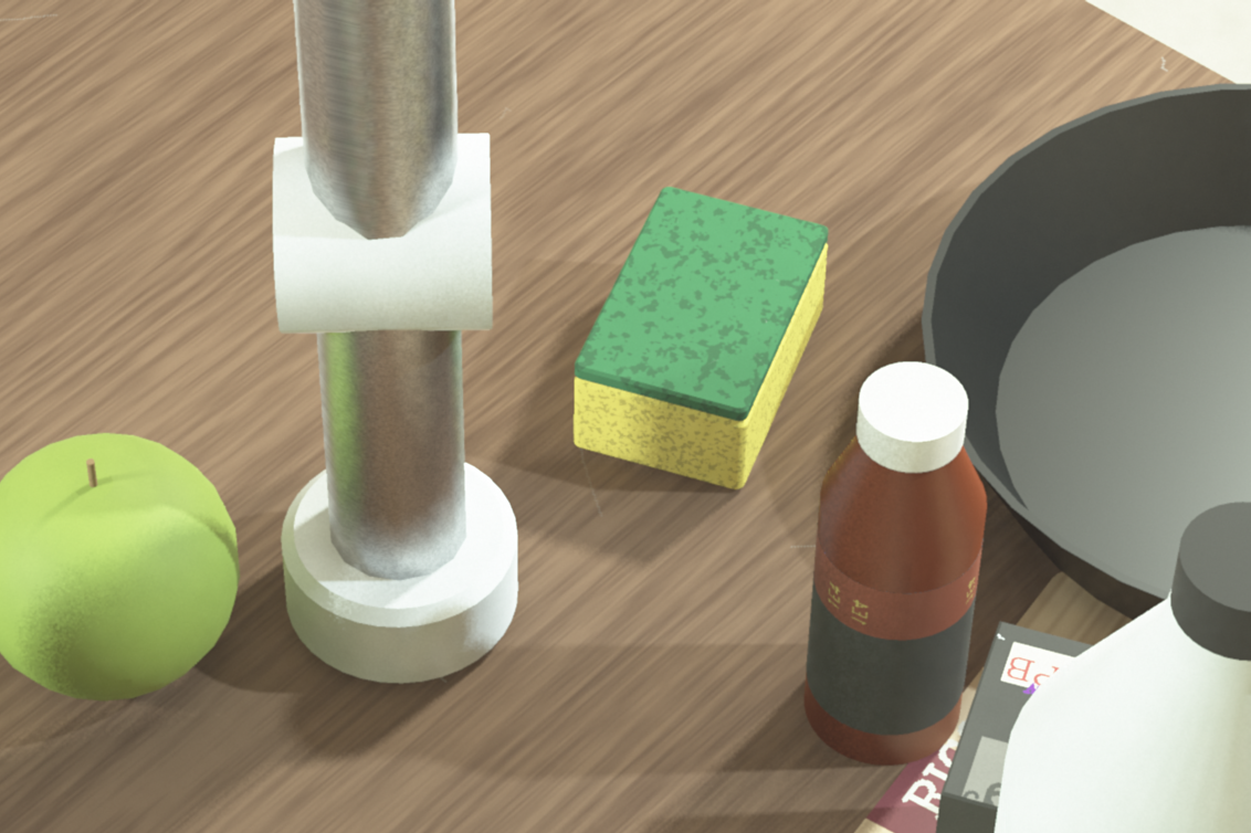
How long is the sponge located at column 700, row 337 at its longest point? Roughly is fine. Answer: 10 centimeters
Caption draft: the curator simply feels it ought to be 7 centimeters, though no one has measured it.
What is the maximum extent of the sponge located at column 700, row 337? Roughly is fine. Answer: 10 centimeters
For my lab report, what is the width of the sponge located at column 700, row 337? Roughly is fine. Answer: 7 centimeters
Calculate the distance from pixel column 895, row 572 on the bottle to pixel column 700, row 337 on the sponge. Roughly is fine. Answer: 16 centimeters
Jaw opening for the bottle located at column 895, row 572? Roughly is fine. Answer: 5 centimeters
